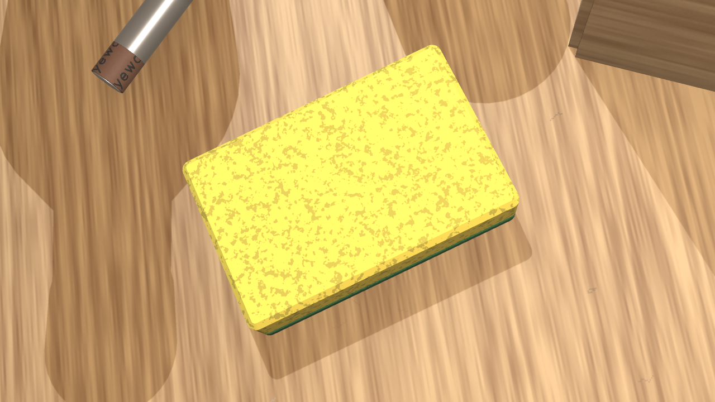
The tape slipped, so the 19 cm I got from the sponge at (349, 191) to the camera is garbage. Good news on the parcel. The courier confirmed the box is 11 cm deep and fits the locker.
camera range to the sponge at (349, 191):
29 cm
